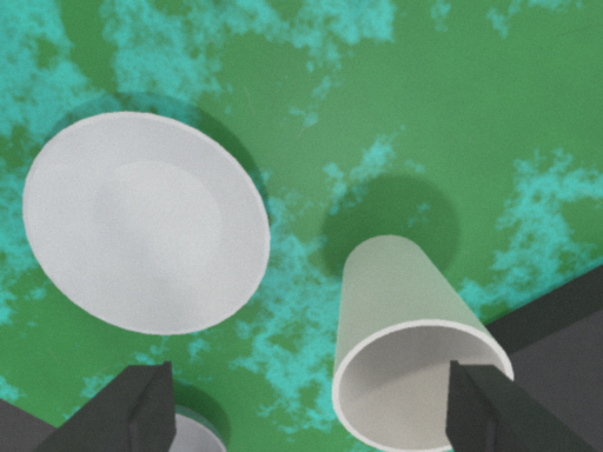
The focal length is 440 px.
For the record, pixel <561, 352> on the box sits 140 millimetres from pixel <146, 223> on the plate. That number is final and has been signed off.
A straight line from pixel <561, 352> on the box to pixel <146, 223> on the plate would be 140 millimetres long.
